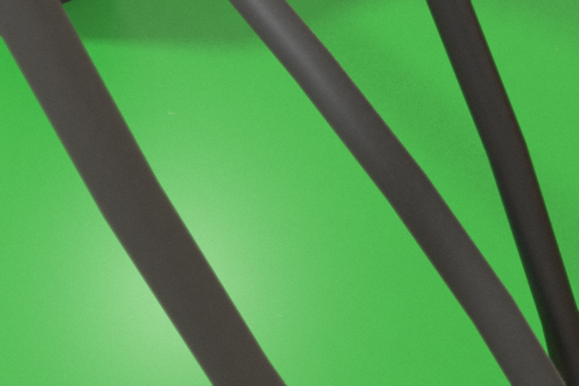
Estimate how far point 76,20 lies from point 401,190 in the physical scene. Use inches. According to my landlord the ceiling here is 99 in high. 16.8
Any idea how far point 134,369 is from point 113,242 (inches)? 2.4
